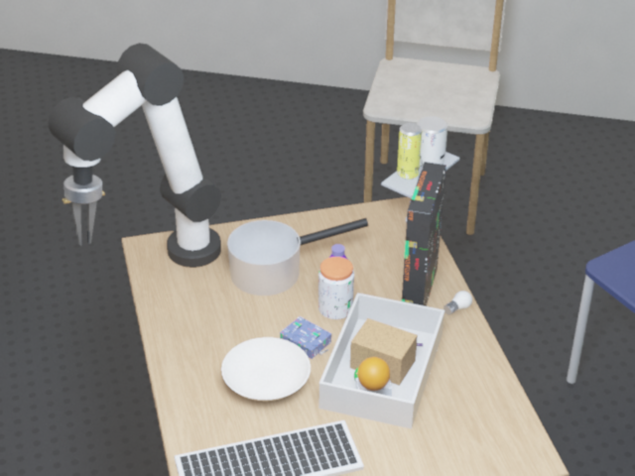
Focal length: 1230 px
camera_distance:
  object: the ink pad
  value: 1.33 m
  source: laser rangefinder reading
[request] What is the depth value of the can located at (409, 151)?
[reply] 2.91 m from the camera.
